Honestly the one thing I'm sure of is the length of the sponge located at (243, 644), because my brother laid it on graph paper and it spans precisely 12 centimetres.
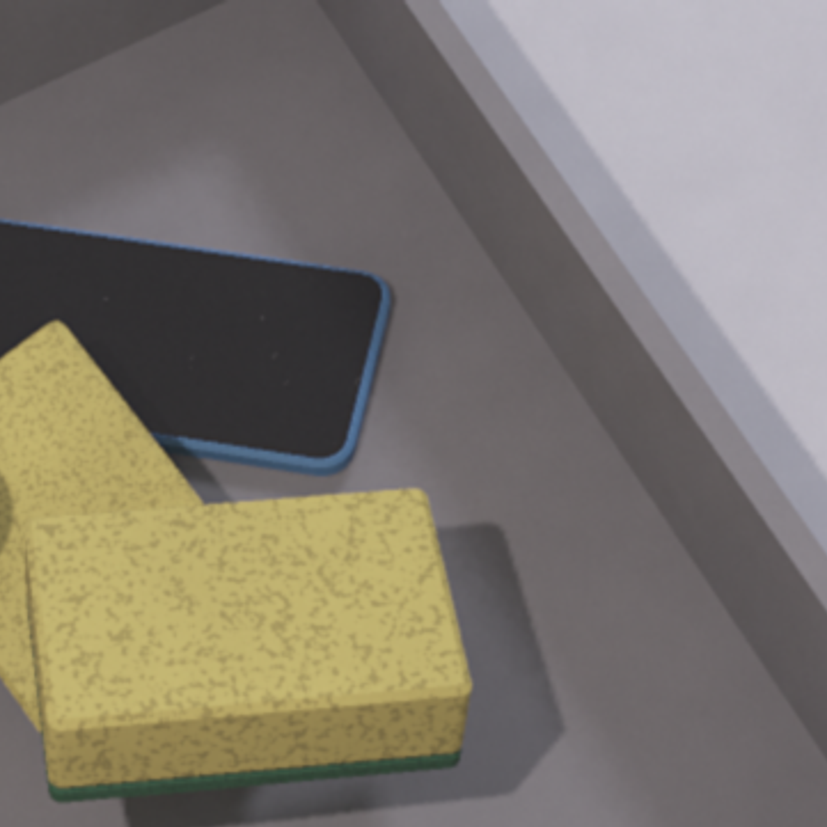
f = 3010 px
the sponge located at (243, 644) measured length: 12 centimetres
